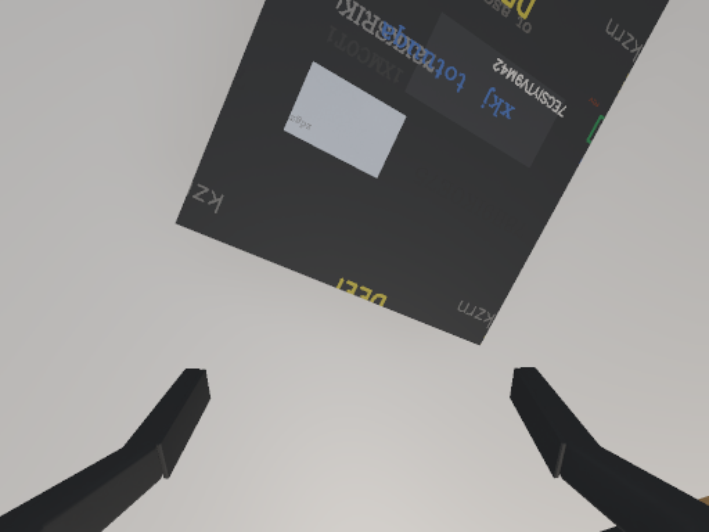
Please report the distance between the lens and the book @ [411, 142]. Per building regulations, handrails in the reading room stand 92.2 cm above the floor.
Approximately 13.8 cm.
